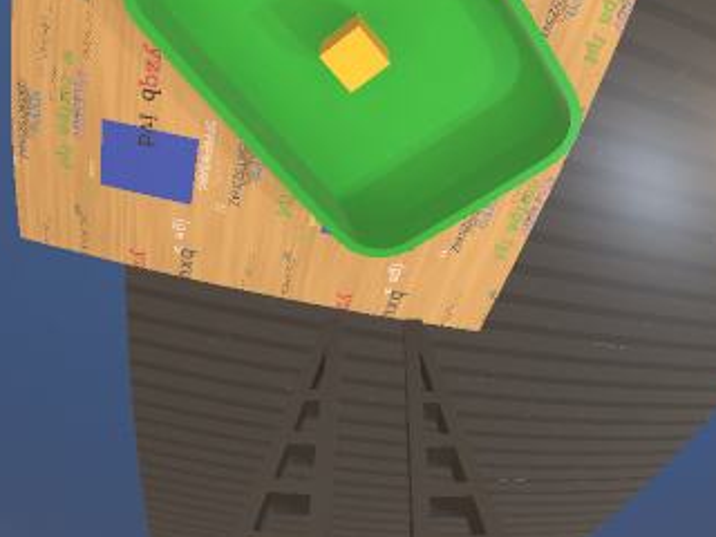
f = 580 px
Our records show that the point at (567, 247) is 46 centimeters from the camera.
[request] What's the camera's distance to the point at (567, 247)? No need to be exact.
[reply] 46 centimeters
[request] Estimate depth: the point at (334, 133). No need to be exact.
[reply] 39 centimeters
